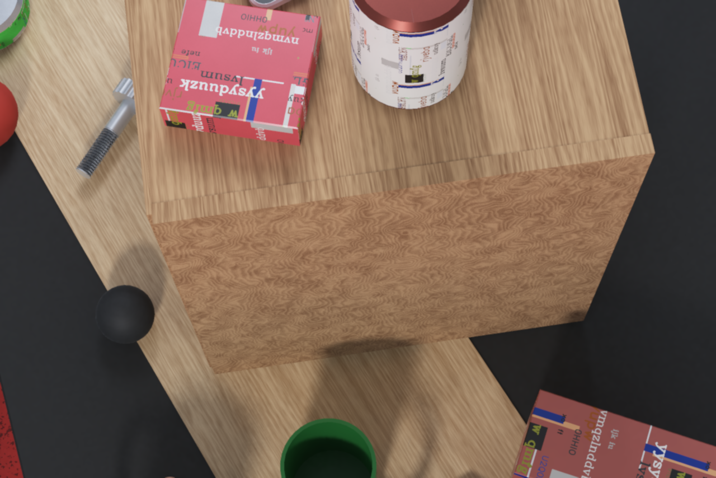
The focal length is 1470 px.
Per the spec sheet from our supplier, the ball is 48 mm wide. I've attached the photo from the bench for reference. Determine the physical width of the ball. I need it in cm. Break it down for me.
Real size ≈ 4.8 cm (given)
So the width is 4.8 cm.
